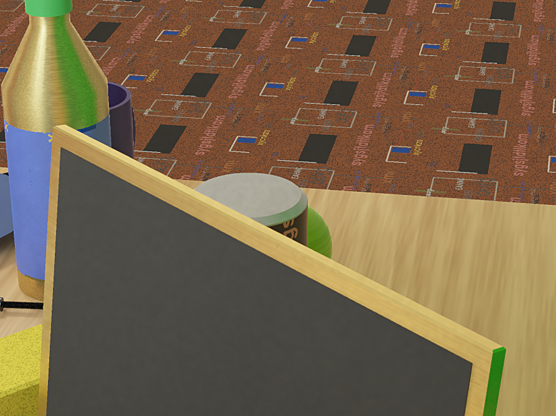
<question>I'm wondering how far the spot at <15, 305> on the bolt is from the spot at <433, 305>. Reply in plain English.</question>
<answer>Looks like 27.8 centimetres.</answer>
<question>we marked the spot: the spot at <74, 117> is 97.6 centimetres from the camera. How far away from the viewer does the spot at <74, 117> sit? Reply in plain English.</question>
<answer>It's 97.6 centimetres away.</answer>
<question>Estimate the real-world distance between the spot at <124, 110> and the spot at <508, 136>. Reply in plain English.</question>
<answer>I get 248.5 centimetres.</answer>
